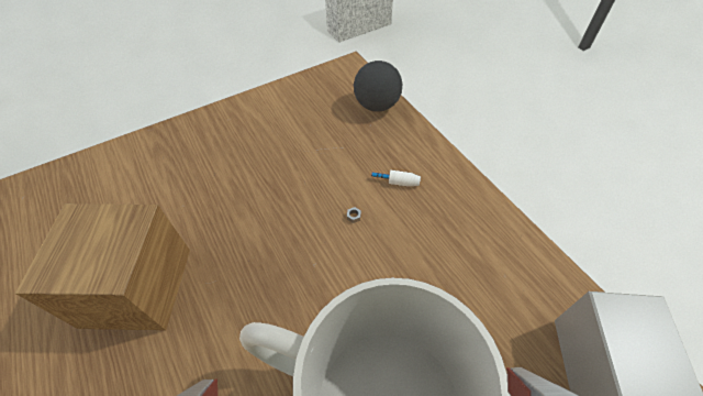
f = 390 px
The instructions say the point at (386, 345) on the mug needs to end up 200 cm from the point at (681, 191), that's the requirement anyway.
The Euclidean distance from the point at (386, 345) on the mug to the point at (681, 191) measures 141.9 cm.
